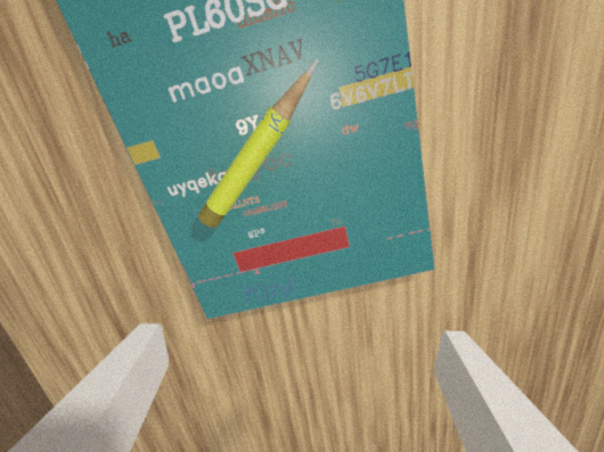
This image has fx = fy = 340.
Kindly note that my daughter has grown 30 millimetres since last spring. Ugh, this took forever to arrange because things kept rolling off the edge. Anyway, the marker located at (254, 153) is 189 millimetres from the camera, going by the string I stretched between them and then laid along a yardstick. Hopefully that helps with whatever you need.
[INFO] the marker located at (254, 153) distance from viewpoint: 189 millimetres
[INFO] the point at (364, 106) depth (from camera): 193 millimetres
